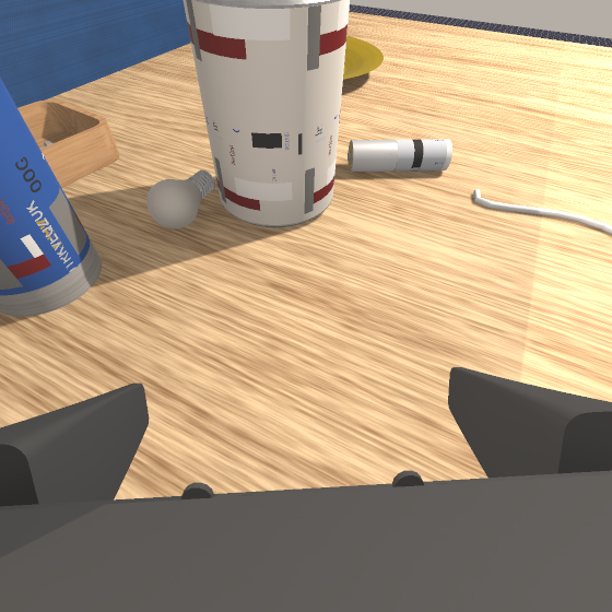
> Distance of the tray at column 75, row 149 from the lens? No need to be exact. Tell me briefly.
Depth: 24 centimetres.
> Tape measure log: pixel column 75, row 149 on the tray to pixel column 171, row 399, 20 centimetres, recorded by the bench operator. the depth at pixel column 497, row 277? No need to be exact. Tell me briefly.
The depth is 20 centimetres.
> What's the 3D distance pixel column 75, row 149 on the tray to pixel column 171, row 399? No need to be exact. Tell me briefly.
20 centimetres
